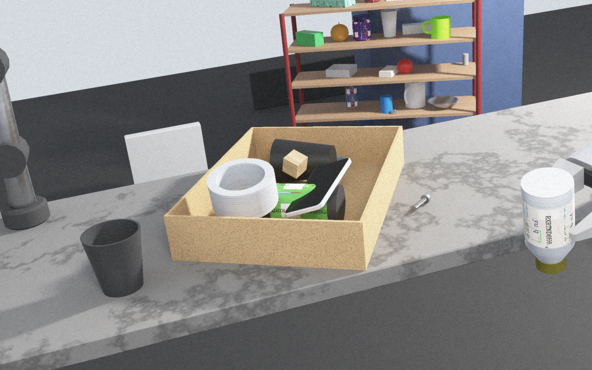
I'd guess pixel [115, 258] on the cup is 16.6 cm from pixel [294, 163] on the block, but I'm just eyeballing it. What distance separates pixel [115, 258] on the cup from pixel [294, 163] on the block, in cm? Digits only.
36.9
